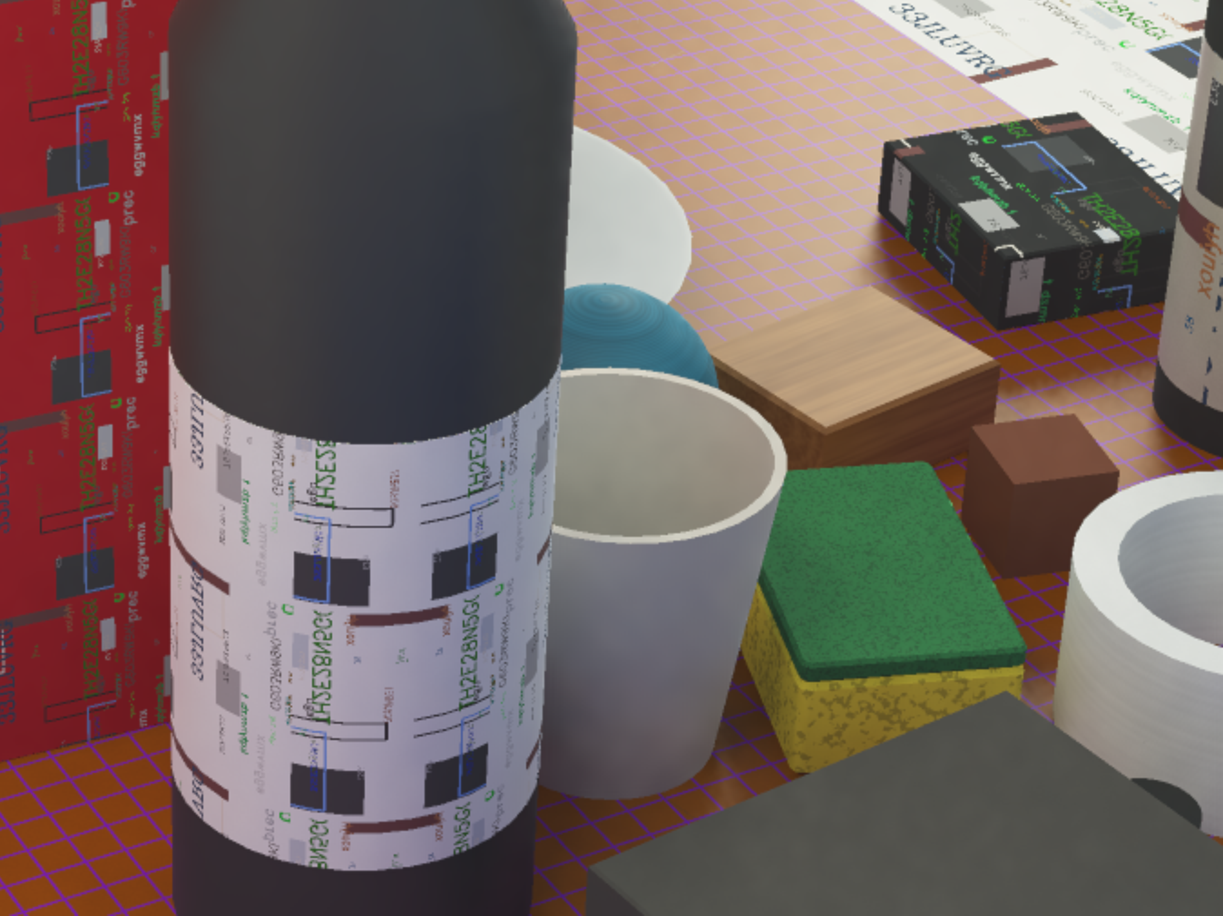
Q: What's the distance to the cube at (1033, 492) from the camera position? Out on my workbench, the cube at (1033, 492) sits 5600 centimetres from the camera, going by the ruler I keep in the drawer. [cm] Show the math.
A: 5600 centimetres can't be right, so I'll go by the picture.
True span ≈ 4.5 cm
Edge pixels: (962, 505), (1117, 486)
Span in pixels = √((1117 - 962)² + (505 - 486)²) = 156 px
Focal length ≈ 3940 px
Distance from the camera = focal length × true span / span in pixels = 3940 × 4.5 / 156 = 113.7 cm
